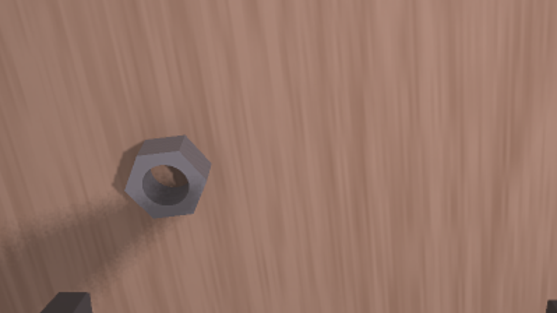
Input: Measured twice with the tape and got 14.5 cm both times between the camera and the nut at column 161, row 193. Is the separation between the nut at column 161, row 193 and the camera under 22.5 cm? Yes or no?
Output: Yes.
